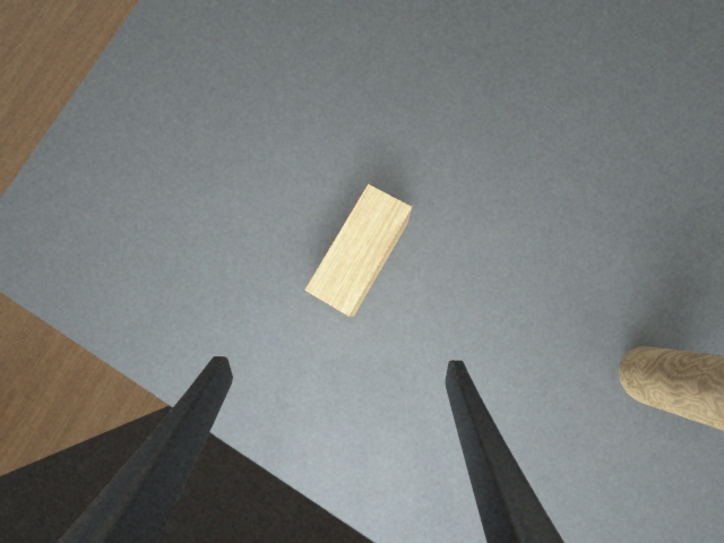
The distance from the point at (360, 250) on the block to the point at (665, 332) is 22.7 cm.
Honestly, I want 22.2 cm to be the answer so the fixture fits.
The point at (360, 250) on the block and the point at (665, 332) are 22.7 cm apart.
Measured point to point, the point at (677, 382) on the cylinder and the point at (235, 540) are 65.3 cm apart.
